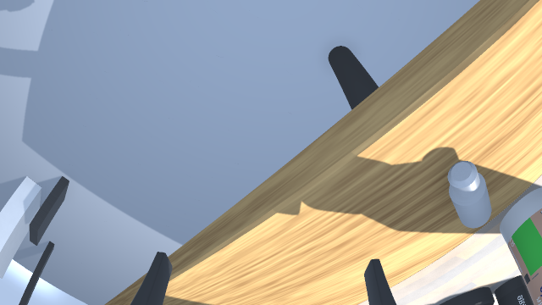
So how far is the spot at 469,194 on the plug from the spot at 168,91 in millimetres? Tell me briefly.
approx 1073 millimeters
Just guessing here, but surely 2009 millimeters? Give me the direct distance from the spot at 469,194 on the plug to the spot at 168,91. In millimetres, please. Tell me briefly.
1073 millimeters
